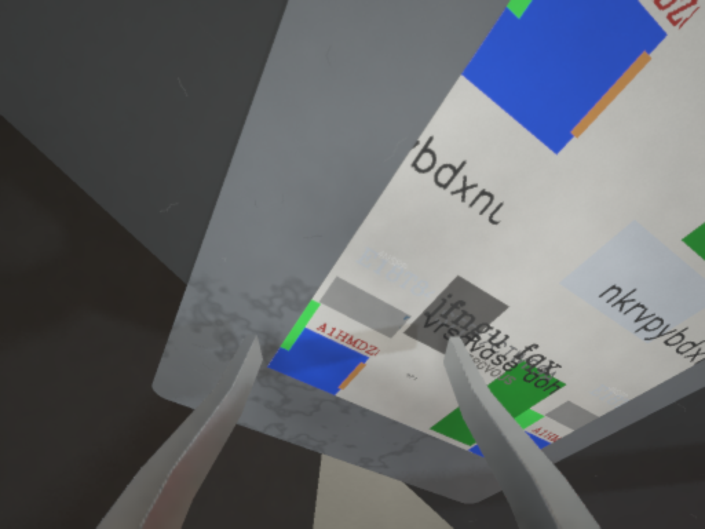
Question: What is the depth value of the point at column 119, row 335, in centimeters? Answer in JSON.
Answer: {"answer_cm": 38.8}

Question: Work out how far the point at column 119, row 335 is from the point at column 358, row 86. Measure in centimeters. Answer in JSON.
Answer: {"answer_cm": 49}

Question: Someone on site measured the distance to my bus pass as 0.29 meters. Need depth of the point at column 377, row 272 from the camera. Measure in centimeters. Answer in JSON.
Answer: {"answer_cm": 12.8}

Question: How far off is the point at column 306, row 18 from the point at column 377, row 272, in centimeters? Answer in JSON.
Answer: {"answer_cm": 9.8}

